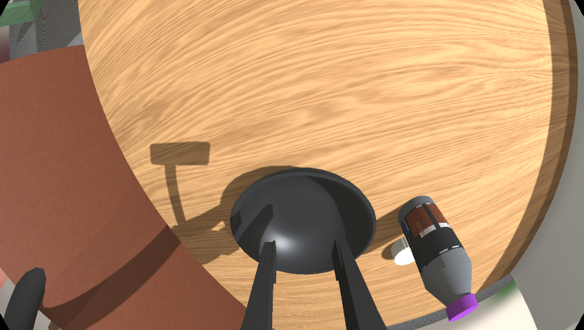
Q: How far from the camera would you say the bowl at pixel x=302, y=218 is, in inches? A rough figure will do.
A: 9
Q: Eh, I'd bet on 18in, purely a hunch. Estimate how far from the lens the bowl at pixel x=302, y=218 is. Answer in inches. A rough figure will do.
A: 9
